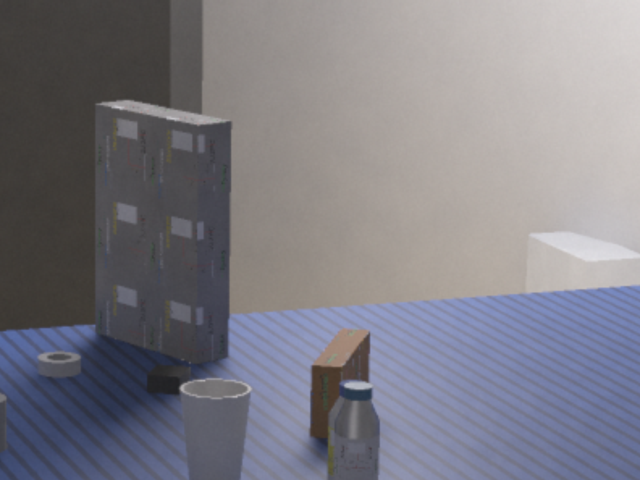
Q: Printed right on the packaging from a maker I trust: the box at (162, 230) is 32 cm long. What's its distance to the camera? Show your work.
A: True size = 32.0 cm (as stated)
Edge pixels: (163, 107), (163, 353)
Size in the image = 353 − 107 = 246 px
Focal length ≈ 2460 px
Distance from the camera = focal length × true size ÷ size in the image = 2460 × 32.0 ÷ 246 = 320.0 cm
